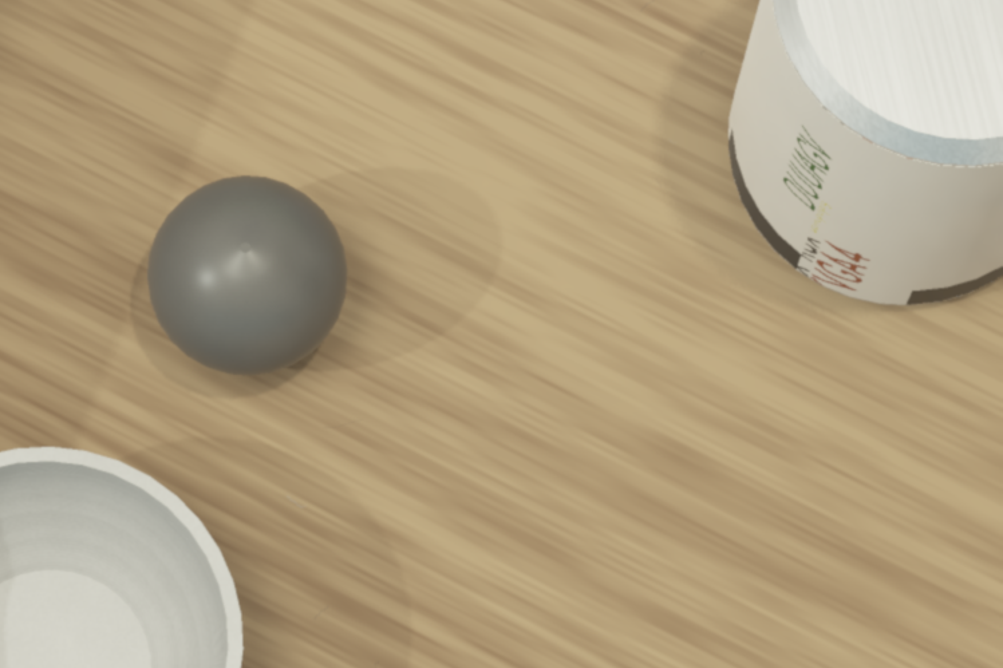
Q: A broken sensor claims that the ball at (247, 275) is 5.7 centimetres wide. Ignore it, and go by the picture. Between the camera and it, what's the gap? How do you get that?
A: Real size ≈ 4.2 cm
Endpoints: (147, 275), (346, 275)
Size in the image = 346 - 147 = 199 px
Focal length ≈ 4550 px
Distance from the camera = focal length * real size / size in the image = 4550 * 4.2 / 199 = 96.0 cm
